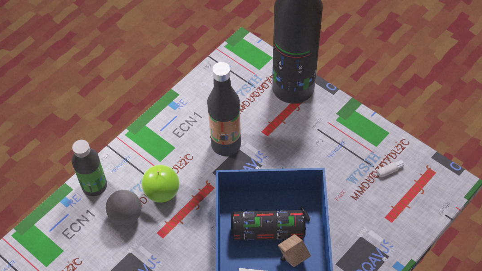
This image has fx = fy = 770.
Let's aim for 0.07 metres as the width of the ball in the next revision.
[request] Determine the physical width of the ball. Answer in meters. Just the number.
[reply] 0.06
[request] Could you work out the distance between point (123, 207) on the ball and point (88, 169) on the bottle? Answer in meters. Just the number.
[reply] 0.1
